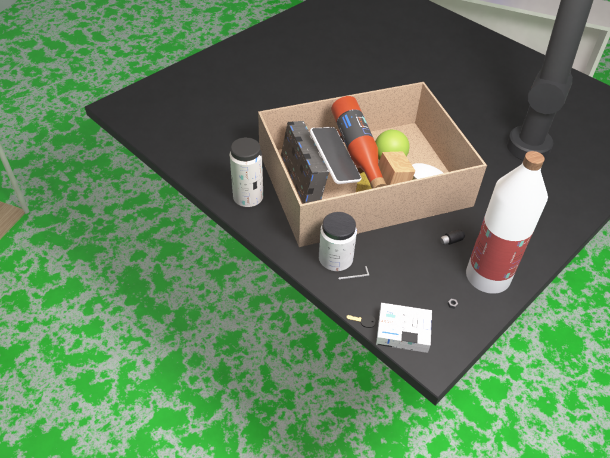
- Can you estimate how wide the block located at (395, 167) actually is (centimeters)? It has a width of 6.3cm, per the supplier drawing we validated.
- 6.3 centimetres
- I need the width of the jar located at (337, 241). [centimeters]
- Approximately 6.8 centimetres
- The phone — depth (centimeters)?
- Approximately 133.4 centimetres
